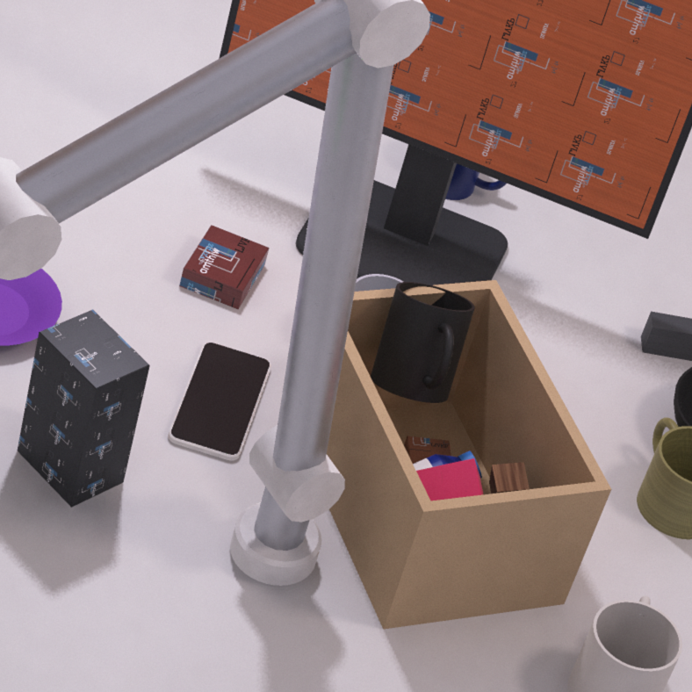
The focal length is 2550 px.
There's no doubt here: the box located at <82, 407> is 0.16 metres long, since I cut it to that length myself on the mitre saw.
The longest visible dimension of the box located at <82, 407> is 0.16 metres.
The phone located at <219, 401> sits 2.28 metres from the camera.
